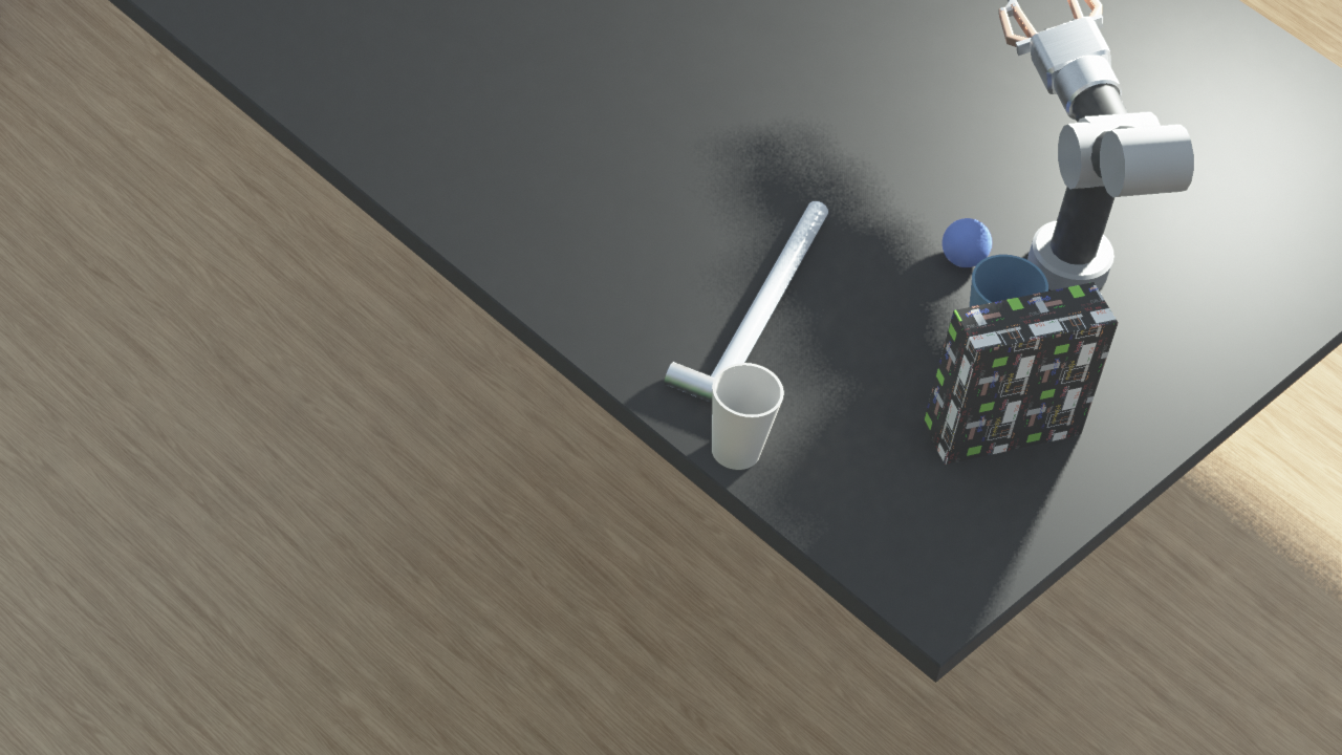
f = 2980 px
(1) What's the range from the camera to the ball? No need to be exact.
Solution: about 340 centimetres
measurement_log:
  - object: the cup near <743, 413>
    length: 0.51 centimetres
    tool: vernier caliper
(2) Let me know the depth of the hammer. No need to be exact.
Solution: about 332 centimetres
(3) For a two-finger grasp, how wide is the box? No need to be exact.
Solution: about 19 centimetres
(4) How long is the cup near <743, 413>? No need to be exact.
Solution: About 11 centimetres, going by the photo. Is 0.51 centimetres a typo?
